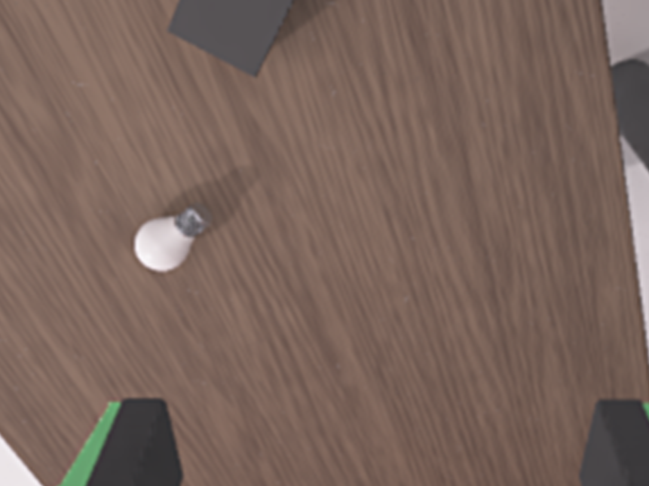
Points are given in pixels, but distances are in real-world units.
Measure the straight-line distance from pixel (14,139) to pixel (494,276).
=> Approximately 31.9 cm.
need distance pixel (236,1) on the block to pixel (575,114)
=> Approximately 20.5 cm.
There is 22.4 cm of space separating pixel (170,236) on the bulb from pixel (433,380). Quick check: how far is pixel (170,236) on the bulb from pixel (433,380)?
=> 22.4 cm.
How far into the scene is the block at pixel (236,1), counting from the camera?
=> Approximately 32.9 cm.
